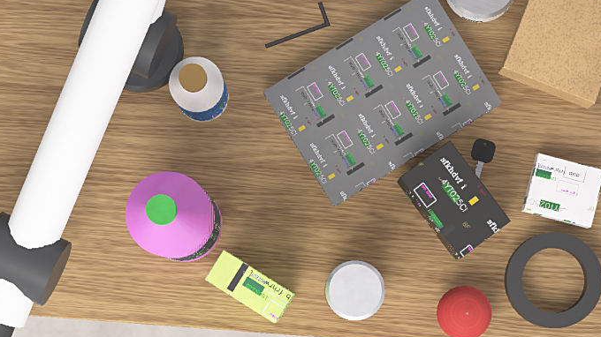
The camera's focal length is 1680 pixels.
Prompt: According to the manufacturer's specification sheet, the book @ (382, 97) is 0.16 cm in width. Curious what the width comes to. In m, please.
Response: I think there's been a mix-up: it looks like 0.16 m, not 0.16 cm.

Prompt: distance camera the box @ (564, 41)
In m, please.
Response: 1.92 m

